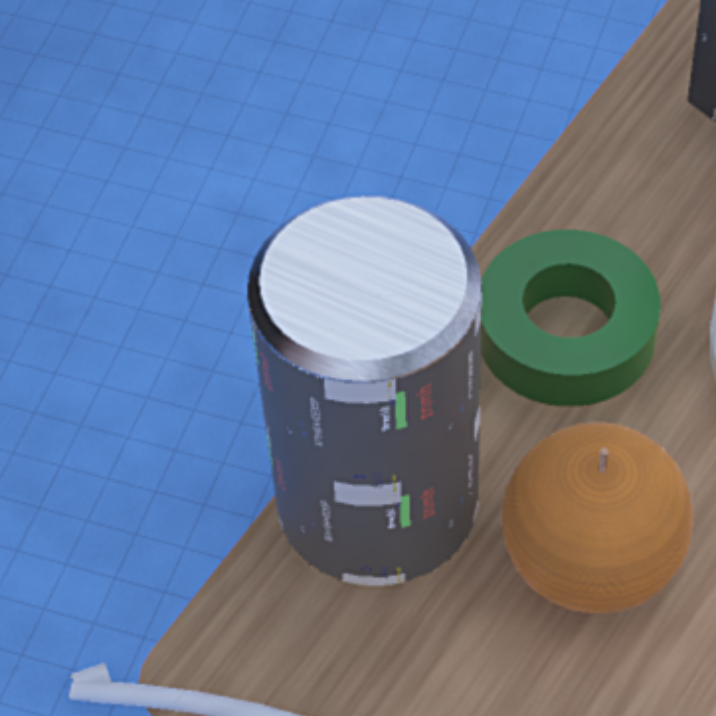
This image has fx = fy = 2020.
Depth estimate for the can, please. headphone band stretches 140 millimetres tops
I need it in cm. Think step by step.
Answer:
True size ≈ 6.3 cm
Endpoints: (262, 391), (479, 391)
Size in the image = 479 - 262 = 217 px
Distance = focal length * true size / size in the image = 2020 * 6.3 / 217 = 58.6 cm
